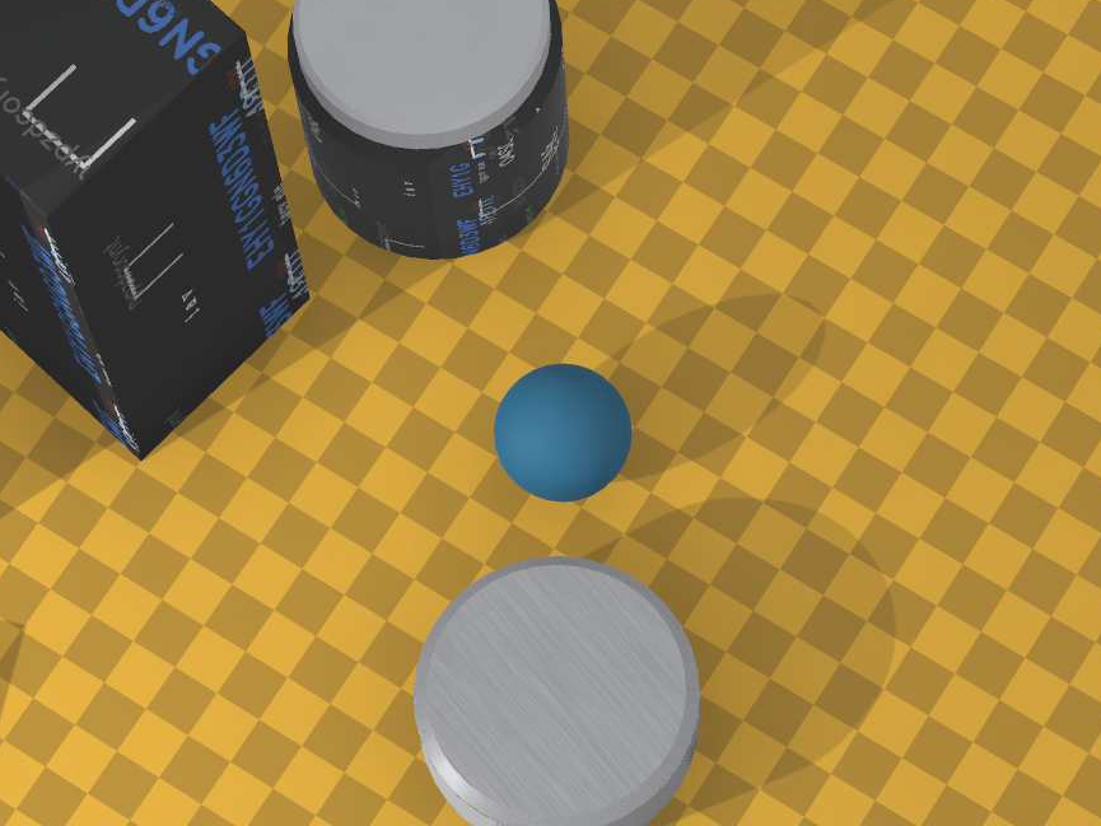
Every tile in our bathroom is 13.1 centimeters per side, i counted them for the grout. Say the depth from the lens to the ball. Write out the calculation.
Physical size: about 4.1 cm
Opposite edges: (514, 481), (610, 384)
Size in the image = sqrt((610 - 514)^2 + (481 - 384)^2) = 136 px
Focal length: about 4100 px
Depth = focal length * physical size / size in the image = 4100 * 4.1 / 136 = 123.6 cm
